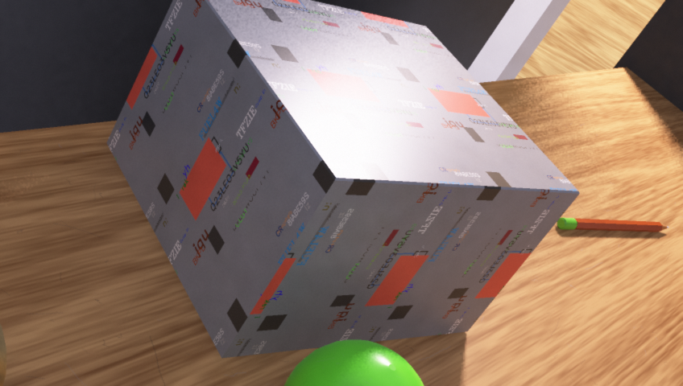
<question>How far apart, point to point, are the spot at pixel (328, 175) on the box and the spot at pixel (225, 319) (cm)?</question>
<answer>Approximately 8.3 centimeters.</answer>
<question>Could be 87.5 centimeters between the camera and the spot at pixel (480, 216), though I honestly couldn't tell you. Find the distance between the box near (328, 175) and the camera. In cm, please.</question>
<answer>Approximately 33.4 centimeters.</answer>
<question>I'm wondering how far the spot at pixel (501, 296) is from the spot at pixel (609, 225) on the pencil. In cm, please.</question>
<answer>Approximately 17.6 centimeters.</answer>
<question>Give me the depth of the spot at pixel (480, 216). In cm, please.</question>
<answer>Approximately 40.3 centimeters.</answer>
